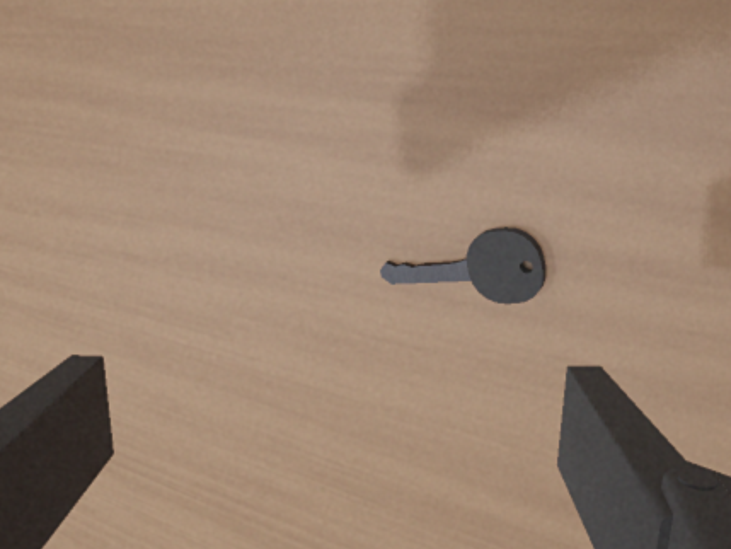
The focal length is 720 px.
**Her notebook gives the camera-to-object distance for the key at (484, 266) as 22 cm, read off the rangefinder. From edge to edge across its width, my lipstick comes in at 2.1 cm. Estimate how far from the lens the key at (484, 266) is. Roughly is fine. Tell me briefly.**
22 cm.

